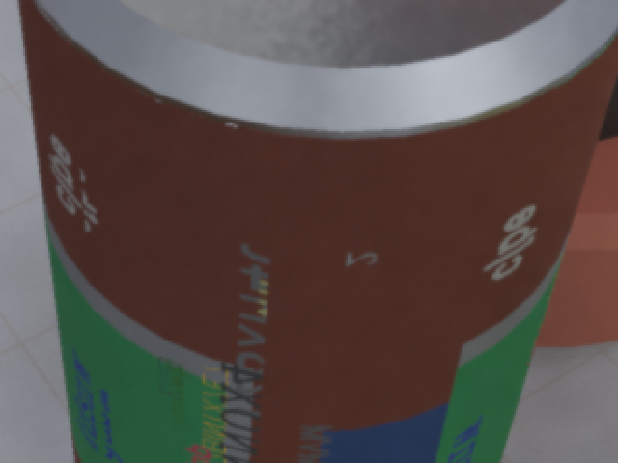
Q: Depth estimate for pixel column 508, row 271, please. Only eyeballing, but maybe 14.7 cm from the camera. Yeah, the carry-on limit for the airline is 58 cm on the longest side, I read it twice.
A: 16.2 cm
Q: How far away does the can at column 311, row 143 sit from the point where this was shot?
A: 13.5 cm
